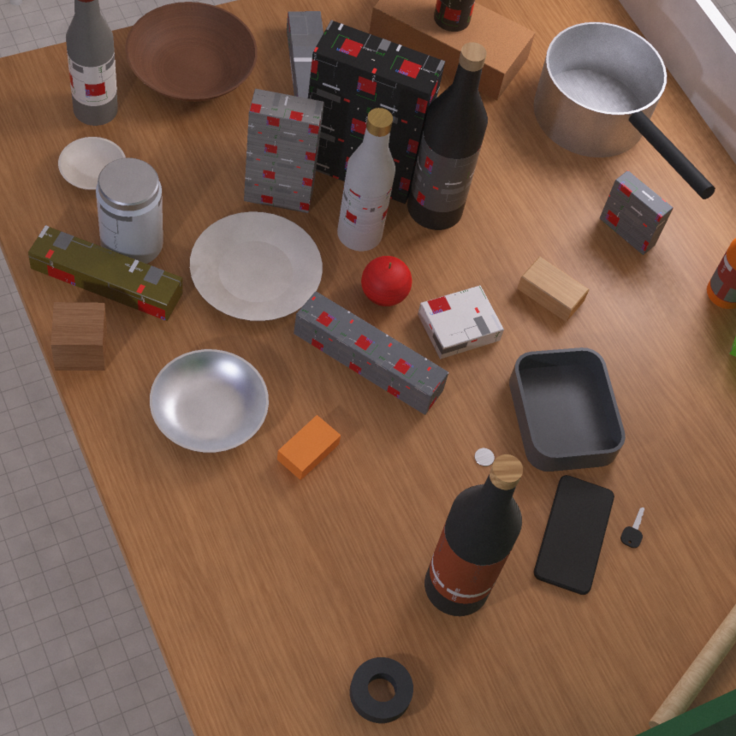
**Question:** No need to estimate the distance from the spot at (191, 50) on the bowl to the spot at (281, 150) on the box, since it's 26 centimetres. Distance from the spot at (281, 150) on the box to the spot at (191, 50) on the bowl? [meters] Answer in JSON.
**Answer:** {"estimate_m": 0.26}

